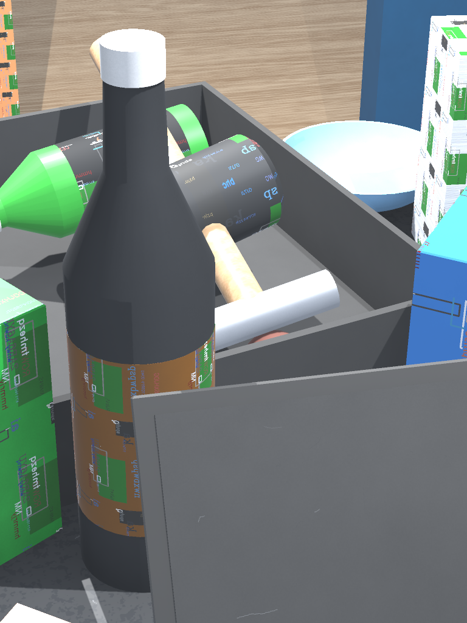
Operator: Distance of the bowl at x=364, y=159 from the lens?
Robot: 1.18 meters
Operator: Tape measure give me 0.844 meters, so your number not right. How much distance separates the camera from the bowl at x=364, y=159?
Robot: 0.844 meters
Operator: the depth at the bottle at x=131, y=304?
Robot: 0.448 meters
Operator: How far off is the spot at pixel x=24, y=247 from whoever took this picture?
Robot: 0.75 meters
